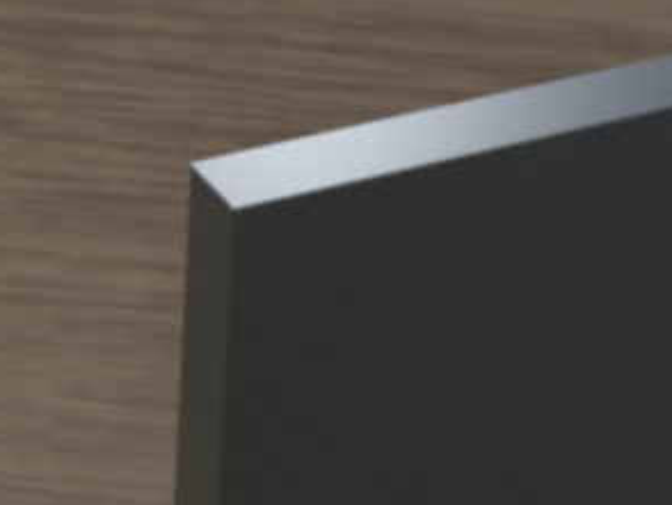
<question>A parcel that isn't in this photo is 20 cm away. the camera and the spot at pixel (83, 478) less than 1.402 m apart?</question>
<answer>no</answer>
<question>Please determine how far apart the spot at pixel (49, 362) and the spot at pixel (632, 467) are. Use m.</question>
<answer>About 0.532 m apart.</answer>
